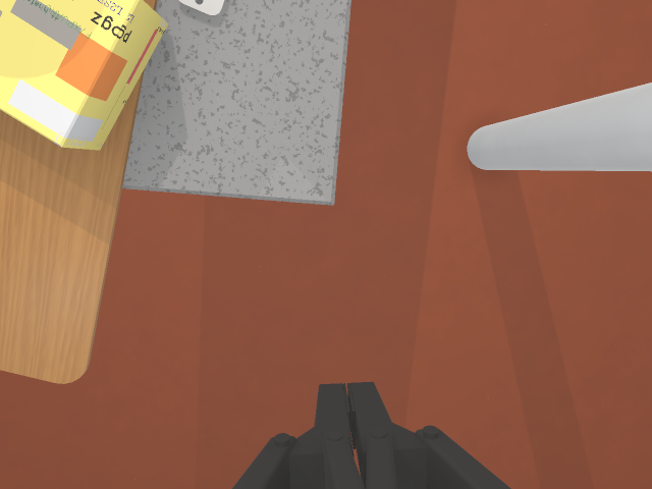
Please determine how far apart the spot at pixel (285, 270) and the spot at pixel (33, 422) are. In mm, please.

684 millimeters

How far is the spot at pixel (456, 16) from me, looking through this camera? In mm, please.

871 millimeters

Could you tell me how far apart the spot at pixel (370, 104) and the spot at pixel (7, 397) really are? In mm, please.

1034 millimeters

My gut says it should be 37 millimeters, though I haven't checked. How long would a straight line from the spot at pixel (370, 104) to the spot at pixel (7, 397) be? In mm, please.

1034 millimeters

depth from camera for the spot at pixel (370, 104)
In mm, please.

899 millimeters

